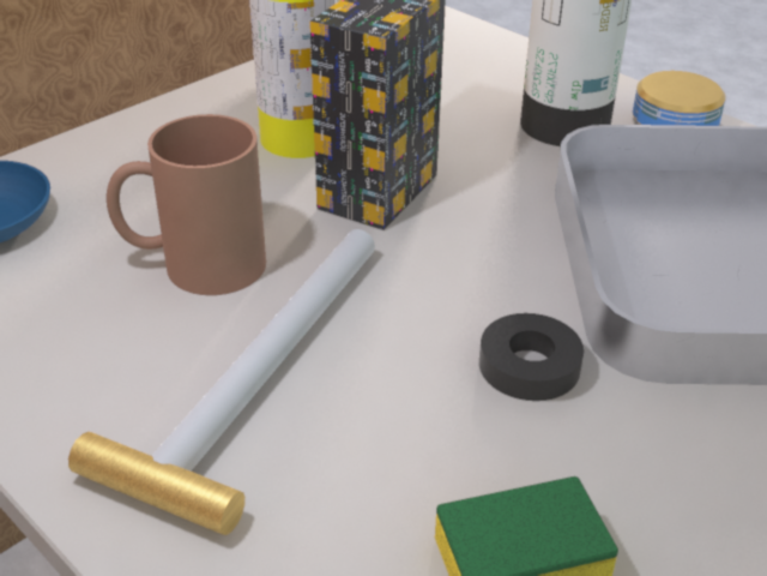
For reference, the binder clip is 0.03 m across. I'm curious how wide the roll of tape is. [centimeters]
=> about 7.1 centimeters
